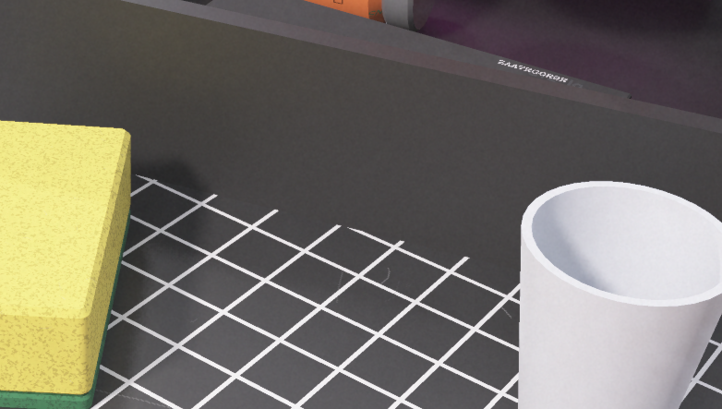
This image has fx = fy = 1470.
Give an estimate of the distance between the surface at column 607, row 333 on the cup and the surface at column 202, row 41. around 20.5 centimeters
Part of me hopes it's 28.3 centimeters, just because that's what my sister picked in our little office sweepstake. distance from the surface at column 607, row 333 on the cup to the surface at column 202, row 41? around 20.5 centimeters
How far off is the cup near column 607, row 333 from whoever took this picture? around 41.8 centimeters
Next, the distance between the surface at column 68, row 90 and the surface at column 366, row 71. around 12.5 centimeters
